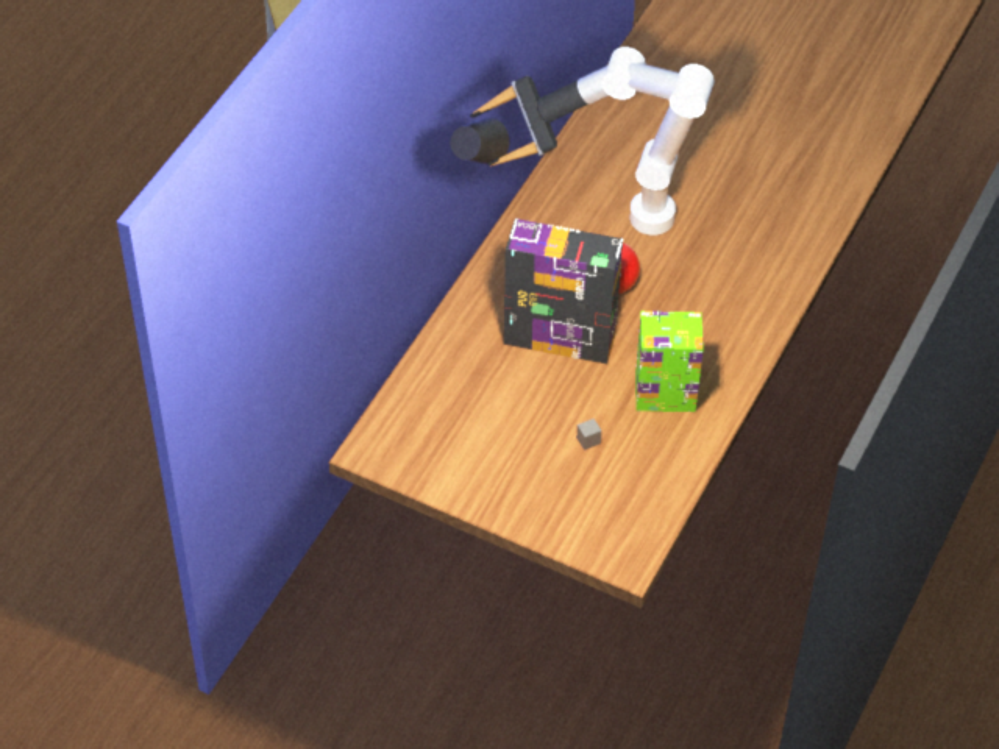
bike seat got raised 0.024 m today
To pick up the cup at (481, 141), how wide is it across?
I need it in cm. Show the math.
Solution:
Depth: about 361.2 cm
Edge pixels: (471, 123), (489, 160)
Apparent size = sqrt((489 - 471)^2 + (160 - 123)^2) = 41 px
Focal length: about 2330 px
Real size = depth * apparent size / focal length = 361.2 * 41 / 2330 = 6.4 cm
